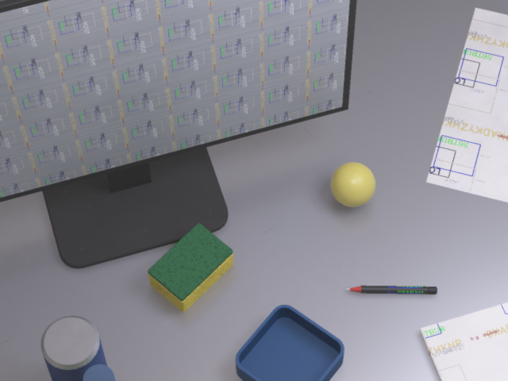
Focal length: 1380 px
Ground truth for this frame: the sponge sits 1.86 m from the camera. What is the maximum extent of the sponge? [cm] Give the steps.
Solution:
Depth = 186.0 cm (from the question)
Edge pixels: (162, 294), (219, 239)
Apparent size = √((219 − 162)² + (294 − 239)²) = 79 px
True size = depth × apparent size ÷ focal length = 186.0 × 79 ÷ 1380 = 10.6 cm
